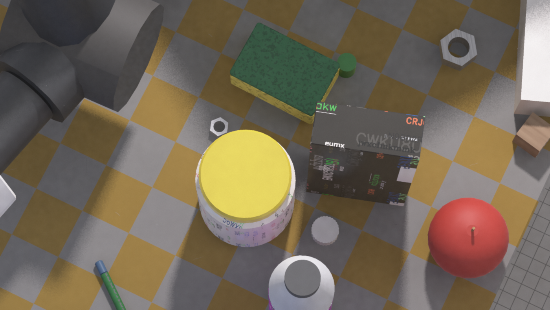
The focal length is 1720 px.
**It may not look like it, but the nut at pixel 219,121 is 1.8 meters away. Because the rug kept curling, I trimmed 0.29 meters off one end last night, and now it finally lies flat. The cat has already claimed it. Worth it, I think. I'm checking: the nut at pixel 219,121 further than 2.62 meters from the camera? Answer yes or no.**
No.

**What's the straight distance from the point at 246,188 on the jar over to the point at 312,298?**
The straight-line distance between the point at 246,188 on the jar and the point at 312,298 is 0.14 meters.

